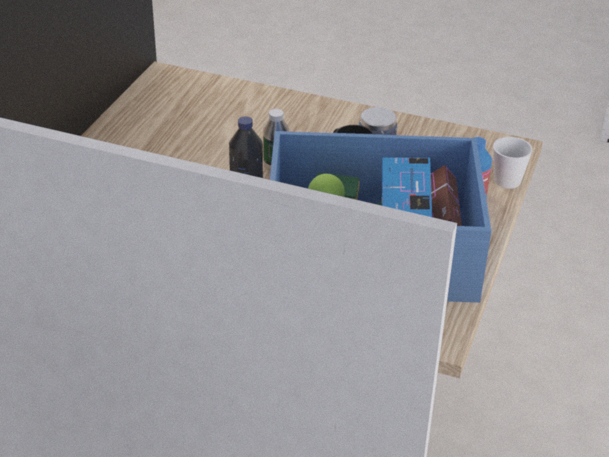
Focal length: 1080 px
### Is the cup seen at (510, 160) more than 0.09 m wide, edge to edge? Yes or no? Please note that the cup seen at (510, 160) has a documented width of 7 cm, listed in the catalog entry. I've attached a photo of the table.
No

